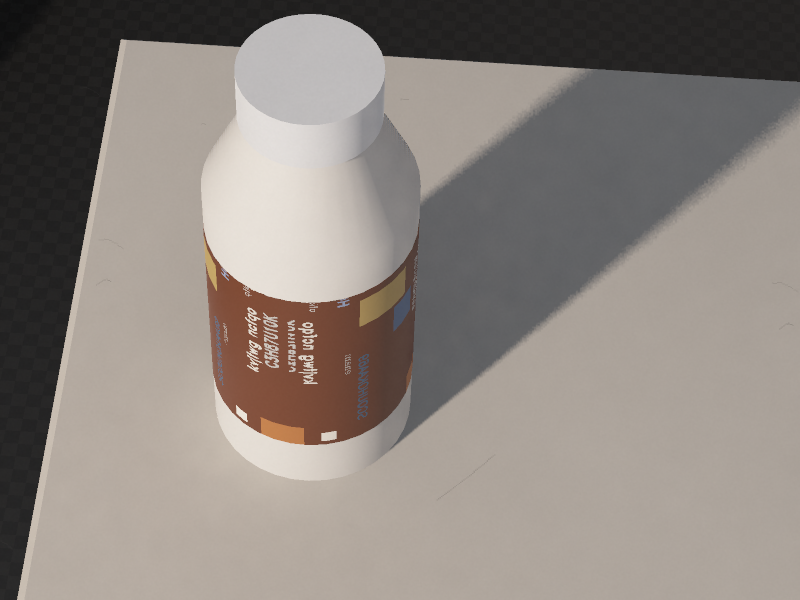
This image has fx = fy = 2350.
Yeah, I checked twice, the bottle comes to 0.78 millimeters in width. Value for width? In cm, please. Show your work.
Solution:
0.78 millimeters can't be right, so I'll go by the picture.
Depth ≈ 49.8 cm
Endpoints: (204, 247), (417, 247)
Span in pixels = 417 − 204 = 213 px
Actual span = depth × span in pixels ÷ focal length = 49.8 × 213 ÷ 2350 = 4.5 cm
